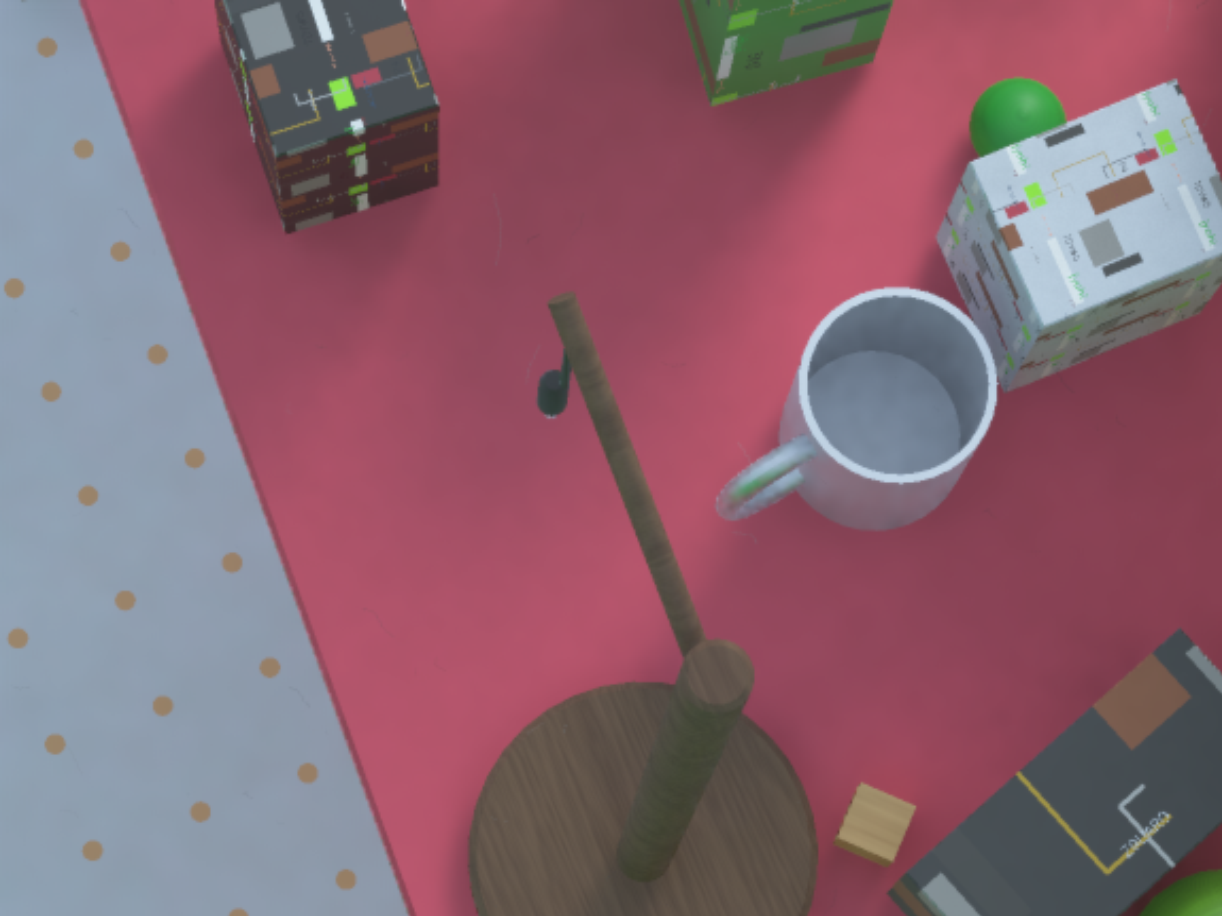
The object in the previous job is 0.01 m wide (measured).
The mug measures 0.07 m across.
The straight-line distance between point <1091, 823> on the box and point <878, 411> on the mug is 0.19 m.
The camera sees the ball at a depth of 1.87 m.
